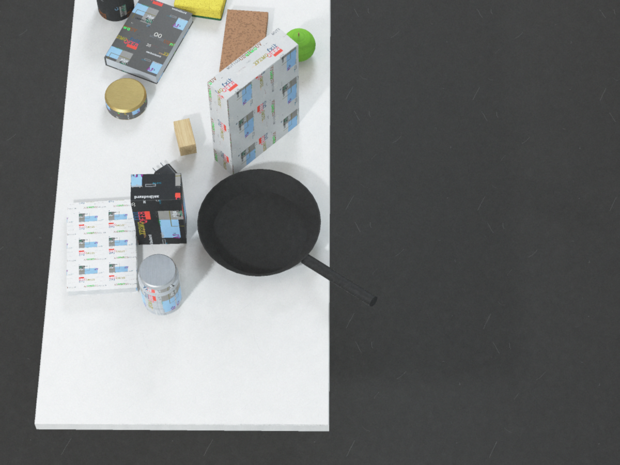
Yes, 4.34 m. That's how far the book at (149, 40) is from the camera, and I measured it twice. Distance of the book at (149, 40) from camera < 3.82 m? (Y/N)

N

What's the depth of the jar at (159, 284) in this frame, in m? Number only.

3.87

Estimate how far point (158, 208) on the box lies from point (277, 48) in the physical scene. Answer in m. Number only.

0.47

